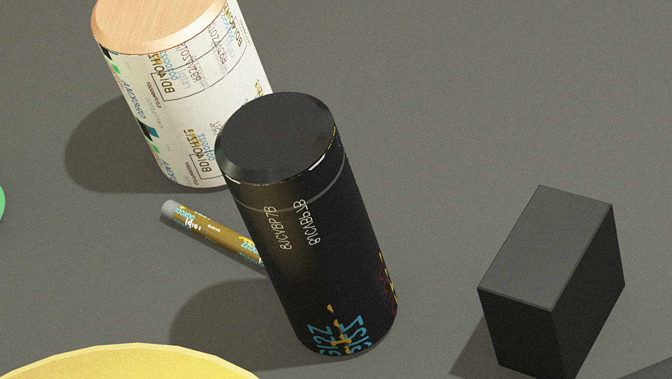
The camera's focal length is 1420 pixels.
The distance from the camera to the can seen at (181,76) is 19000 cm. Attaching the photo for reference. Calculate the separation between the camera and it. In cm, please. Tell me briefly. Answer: About 71.1 cm, going by the photo. Is 19000 cm a typo?
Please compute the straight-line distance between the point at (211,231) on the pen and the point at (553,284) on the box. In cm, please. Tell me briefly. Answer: Looks like 21.2 cm.
